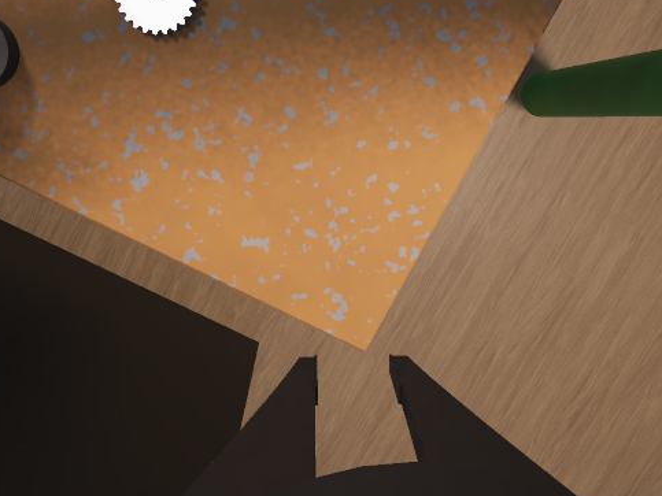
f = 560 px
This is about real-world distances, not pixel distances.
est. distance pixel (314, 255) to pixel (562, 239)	96.5 cm
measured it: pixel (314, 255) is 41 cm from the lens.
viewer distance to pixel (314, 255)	41 cm
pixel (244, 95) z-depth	38.2 cm
